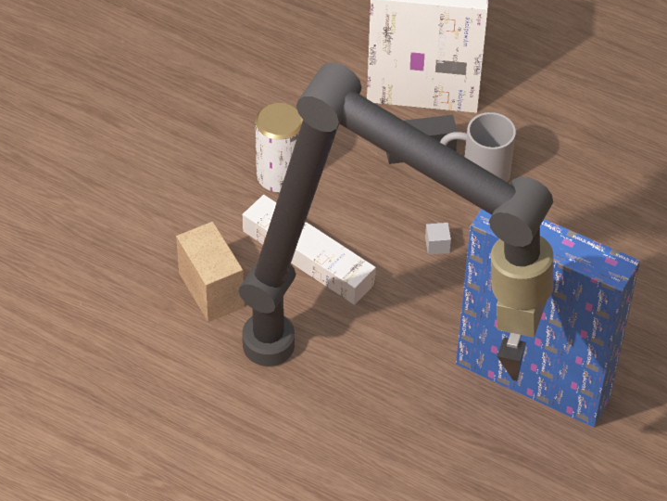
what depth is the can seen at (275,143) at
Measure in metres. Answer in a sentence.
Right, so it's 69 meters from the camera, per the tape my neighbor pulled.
That 69 meters doesn't fit this picture. I'd estimate 2.8 meters.
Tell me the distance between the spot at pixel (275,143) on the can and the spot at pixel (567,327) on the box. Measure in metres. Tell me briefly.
Estimated: 0.51 meters.
